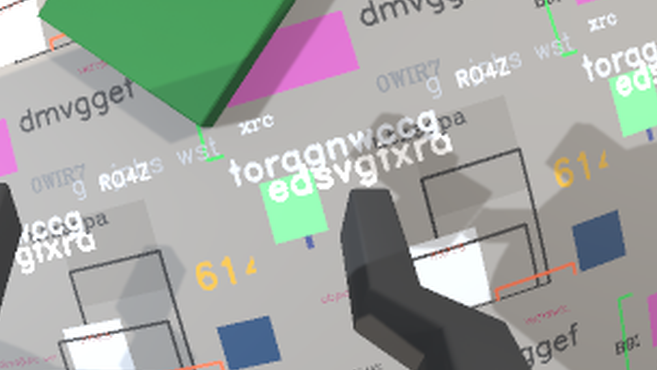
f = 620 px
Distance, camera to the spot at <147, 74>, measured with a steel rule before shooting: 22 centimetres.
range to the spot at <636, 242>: 25 centimetres
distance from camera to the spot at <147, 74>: 22 centimetres
